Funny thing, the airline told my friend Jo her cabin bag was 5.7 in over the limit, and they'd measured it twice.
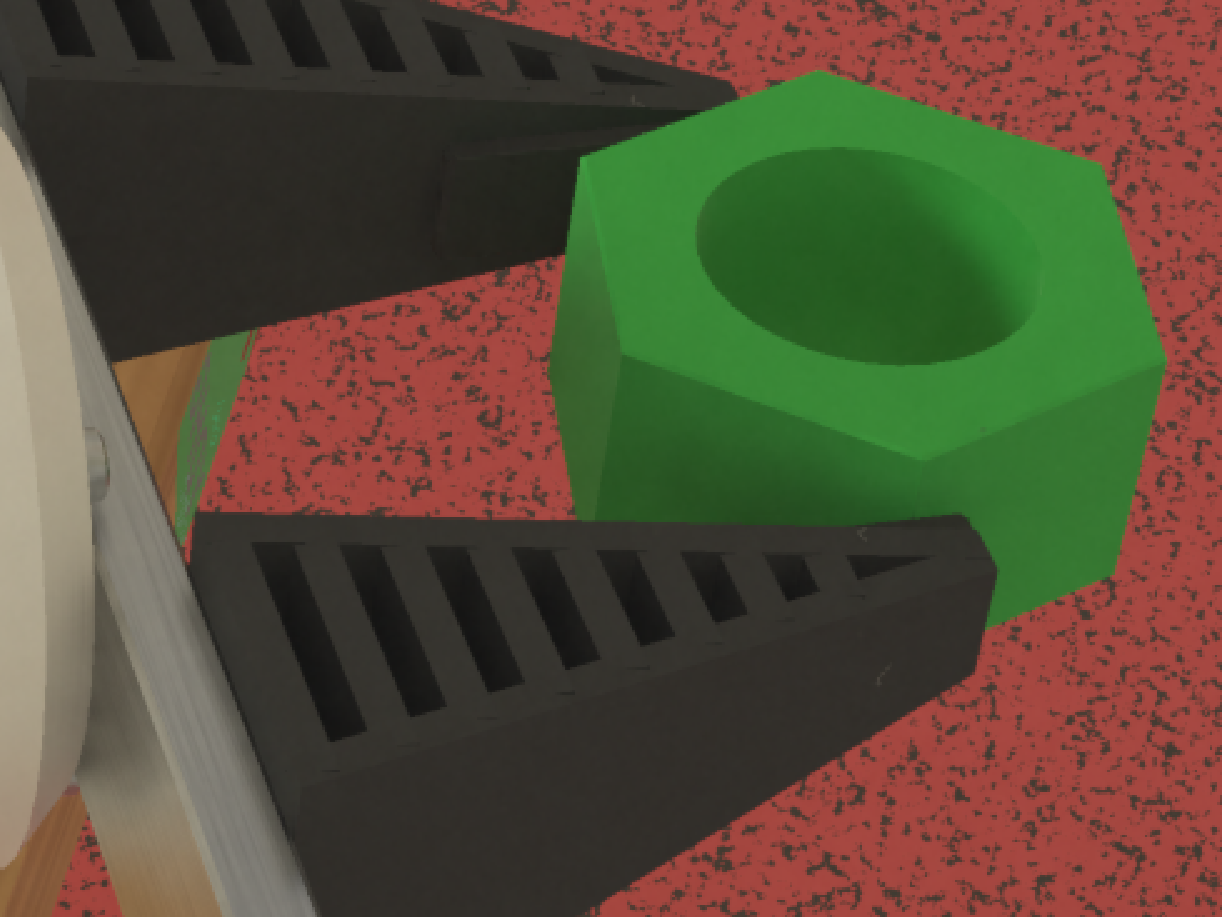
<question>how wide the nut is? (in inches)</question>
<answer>1.7 in</answer>
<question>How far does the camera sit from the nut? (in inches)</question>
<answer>The depth is 15.8 in.</answer>
